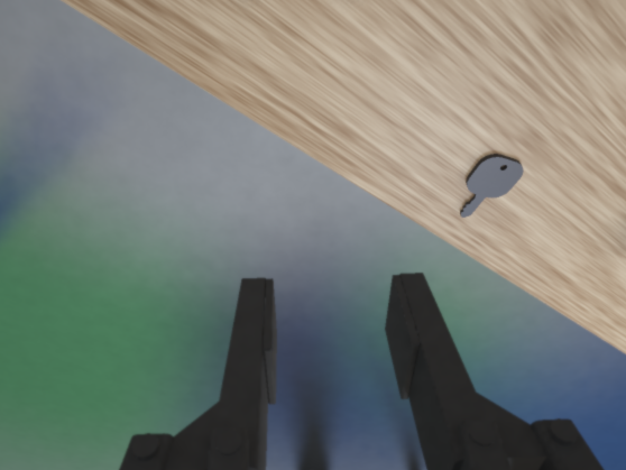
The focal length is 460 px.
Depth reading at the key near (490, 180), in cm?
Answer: 27.4
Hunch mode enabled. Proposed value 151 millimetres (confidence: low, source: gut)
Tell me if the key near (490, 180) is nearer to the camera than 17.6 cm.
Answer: No.
